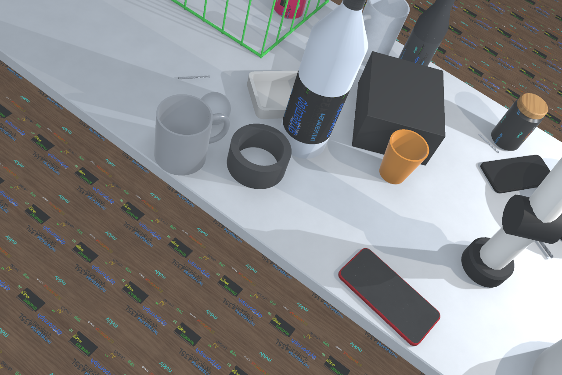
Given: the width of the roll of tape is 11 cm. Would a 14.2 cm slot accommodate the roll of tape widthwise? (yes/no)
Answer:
Yes.
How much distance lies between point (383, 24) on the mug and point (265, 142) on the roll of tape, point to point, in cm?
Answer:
41.3 cm.
